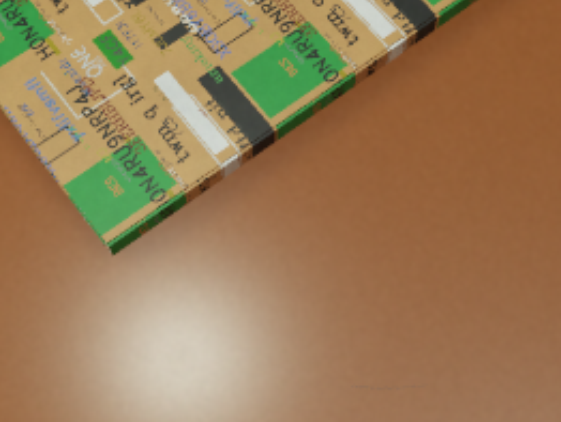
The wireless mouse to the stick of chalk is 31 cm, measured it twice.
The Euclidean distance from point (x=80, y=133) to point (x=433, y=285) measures 12.2 cm.
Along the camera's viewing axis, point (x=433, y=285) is 34.7 cm out.
